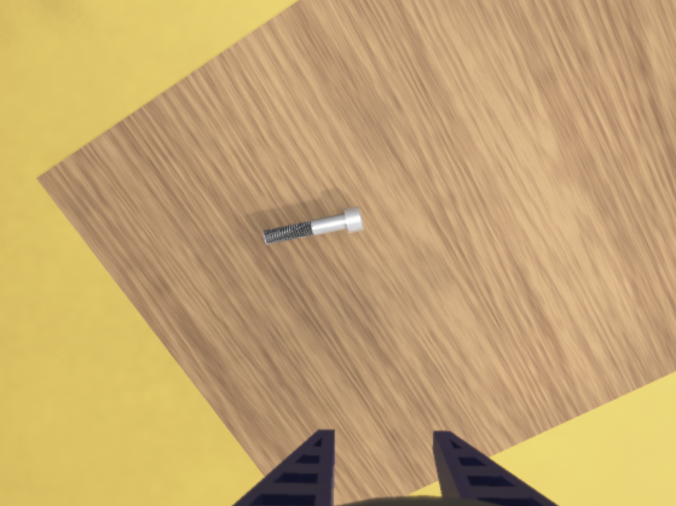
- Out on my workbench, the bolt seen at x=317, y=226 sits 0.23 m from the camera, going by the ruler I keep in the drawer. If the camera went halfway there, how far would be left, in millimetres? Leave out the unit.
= 115
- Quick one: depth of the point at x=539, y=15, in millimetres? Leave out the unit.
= 212
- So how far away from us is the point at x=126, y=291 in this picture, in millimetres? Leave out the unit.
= 251
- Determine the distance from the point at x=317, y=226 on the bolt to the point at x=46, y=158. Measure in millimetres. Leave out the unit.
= 136
